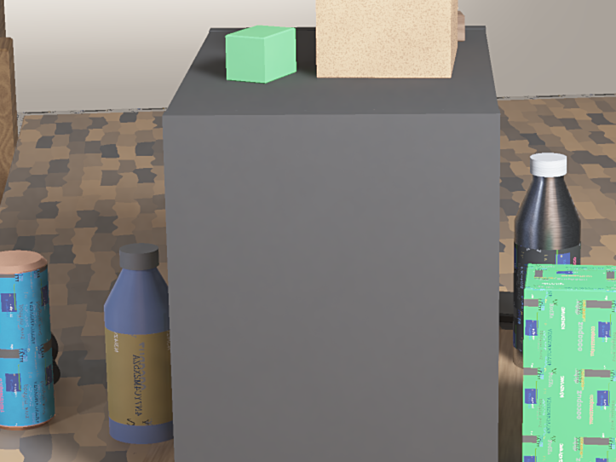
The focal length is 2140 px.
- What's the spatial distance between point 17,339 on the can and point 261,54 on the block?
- About 0.3 m
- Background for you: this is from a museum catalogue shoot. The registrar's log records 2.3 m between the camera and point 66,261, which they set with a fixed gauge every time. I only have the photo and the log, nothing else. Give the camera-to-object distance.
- 2.3 m
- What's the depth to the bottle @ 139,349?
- About 1.7 m
